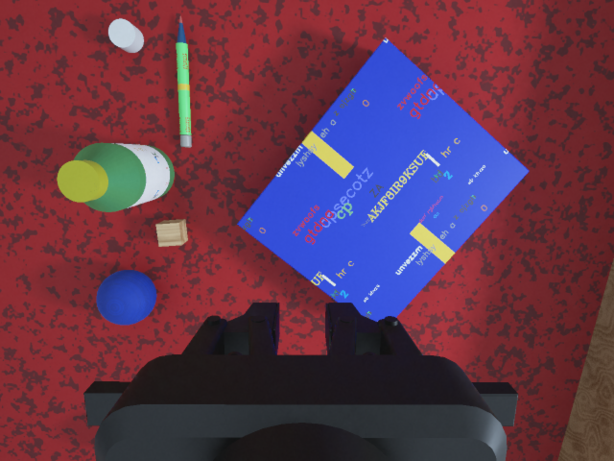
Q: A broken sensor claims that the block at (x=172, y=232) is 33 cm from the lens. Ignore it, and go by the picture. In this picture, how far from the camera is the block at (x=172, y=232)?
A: approx. 39 cm
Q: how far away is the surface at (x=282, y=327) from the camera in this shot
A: approx. 44 cm
